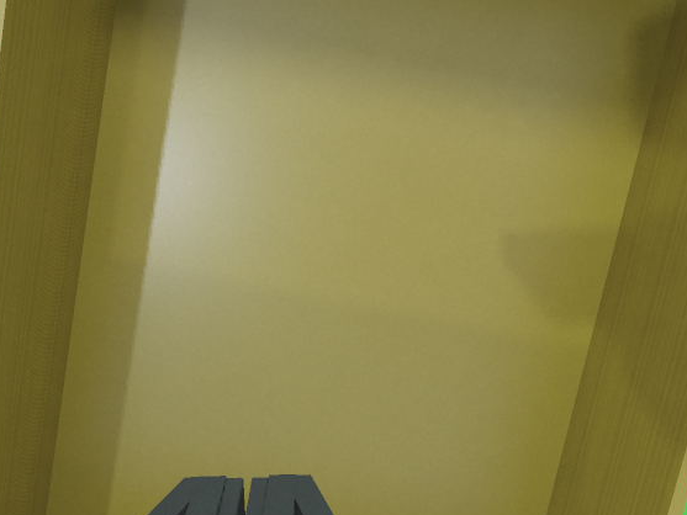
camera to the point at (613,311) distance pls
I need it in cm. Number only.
25.1
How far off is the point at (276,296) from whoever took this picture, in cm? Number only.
26.4
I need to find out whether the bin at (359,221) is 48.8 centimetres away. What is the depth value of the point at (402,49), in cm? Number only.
24.7
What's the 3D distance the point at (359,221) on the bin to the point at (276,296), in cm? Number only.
4.3
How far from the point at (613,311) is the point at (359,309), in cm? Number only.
9.3
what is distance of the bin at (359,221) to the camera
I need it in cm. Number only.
25.8
